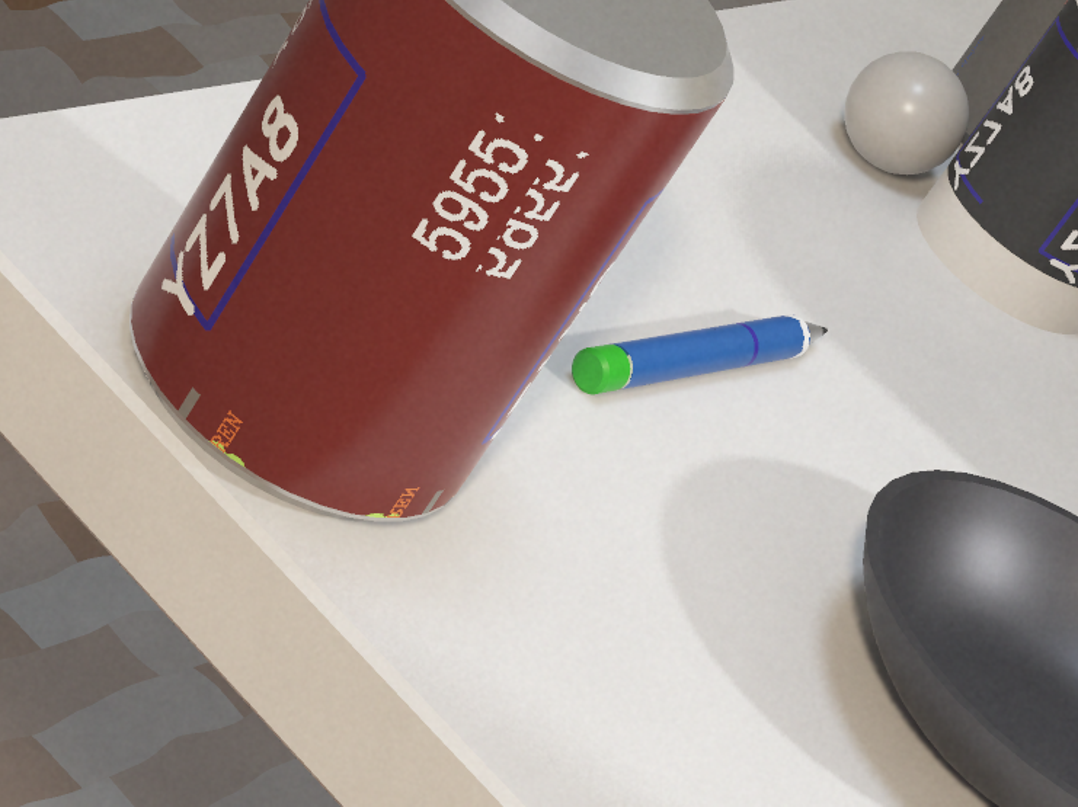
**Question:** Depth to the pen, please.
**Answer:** about 72.1 cm

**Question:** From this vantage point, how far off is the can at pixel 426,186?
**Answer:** about 57.5 cm

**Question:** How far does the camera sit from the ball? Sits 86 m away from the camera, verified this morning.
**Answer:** 86 m can't be right. It looks like about 85.9 cm.

